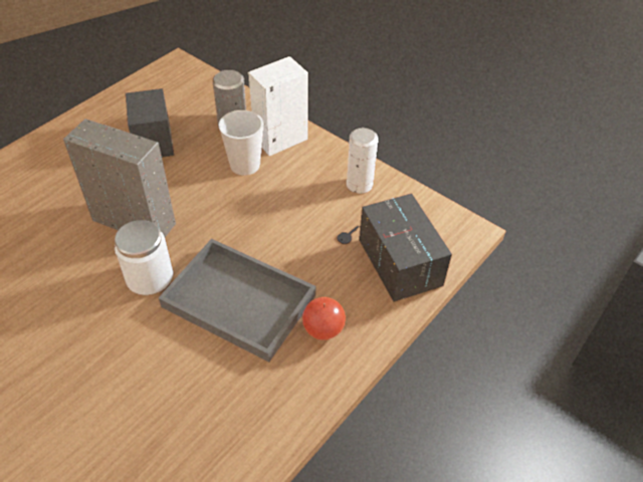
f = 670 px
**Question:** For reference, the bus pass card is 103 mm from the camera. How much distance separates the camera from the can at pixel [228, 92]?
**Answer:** 1396 mm

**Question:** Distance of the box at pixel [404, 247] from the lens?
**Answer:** 1150 mm

